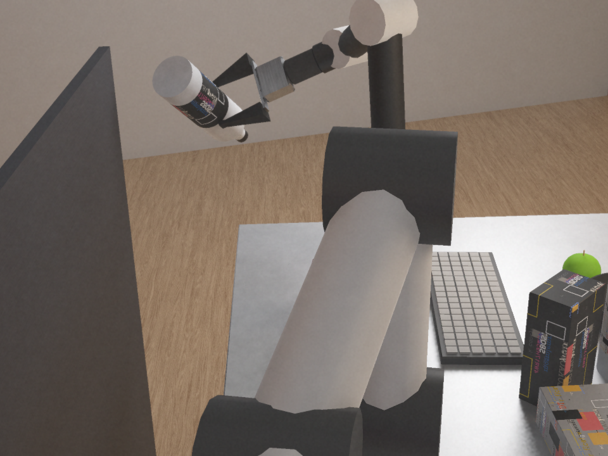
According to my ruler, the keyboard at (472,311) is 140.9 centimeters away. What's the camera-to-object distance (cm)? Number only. 140.9
